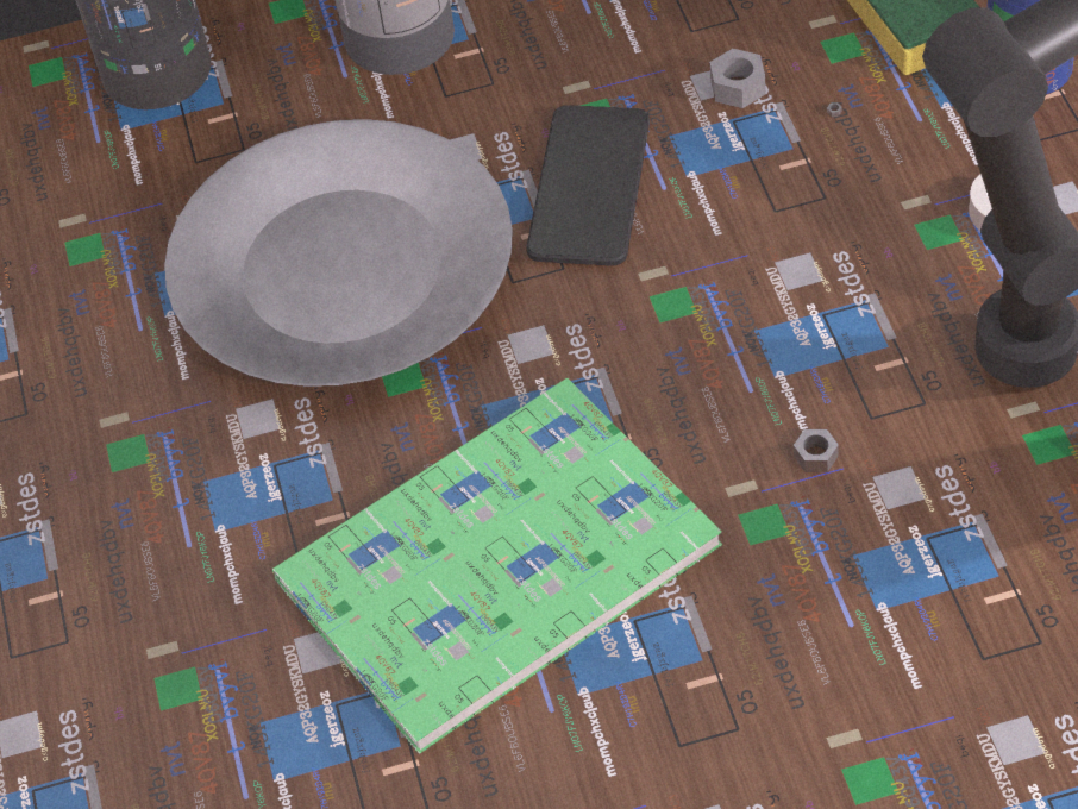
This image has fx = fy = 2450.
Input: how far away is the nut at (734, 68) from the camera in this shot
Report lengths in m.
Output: 1.86 meters.
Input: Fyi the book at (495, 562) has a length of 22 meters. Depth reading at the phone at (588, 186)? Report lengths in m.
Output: 1.8 meters.
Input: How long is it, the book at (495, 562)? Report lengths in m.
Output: I think there's been a mix-up: it looks like 0.25 meters, not 22 meters.
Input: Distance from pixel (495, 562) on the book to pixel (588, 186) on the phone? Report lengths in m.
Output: 0.34 meters.
